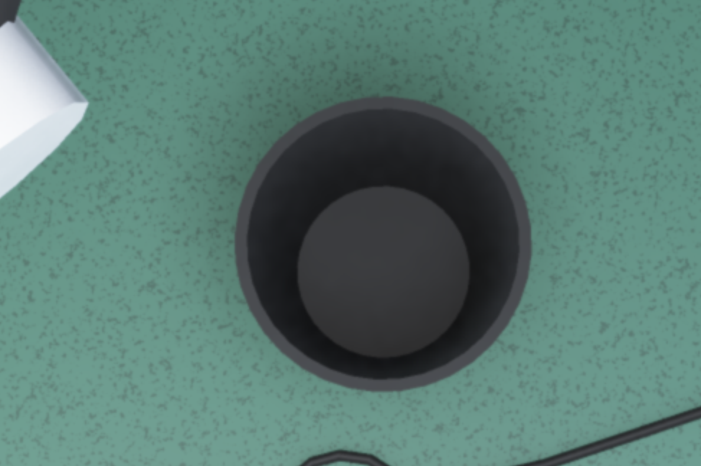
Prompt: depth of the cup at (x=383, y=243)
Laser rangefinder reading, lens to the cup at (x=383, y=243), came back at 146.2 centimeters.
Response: 146.2 centimeters

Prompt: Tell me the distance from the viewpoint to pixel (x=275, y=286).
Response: Approximately 141.2 centimeters

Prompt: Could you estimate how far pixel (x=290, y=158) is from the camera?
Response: Approximately 138.4 centimeters

